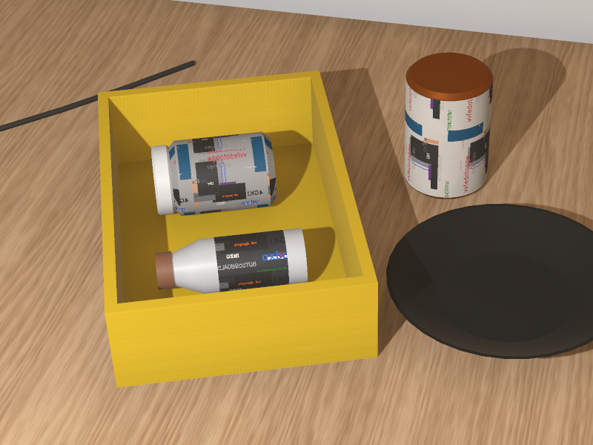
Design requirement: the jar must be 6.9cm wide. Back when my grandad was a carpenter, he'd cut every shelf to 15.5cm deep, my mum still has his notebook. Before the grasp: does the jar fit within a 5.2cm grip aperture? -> no
